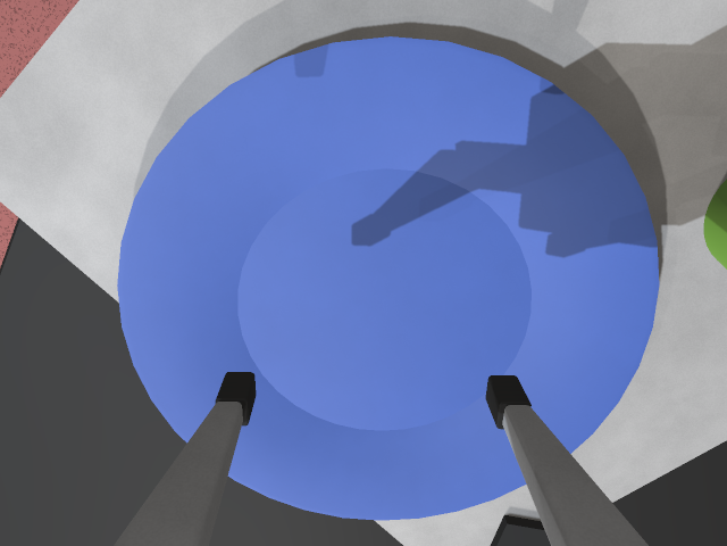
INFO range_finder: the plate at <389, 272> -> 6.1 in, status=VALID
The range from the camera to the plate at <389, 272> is 6.1 in.
